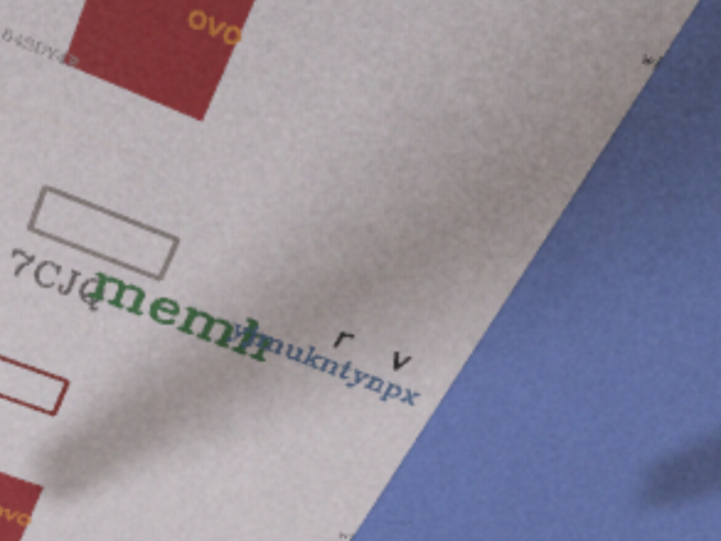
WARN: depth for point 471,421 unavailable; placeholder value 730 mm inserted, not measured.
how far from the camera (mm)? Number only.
151
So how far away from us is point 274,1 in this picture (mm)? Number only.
120
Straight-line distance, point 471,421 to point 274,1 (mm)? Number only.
67
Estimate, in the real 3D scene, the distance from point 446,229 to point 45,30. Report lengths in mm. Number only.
56
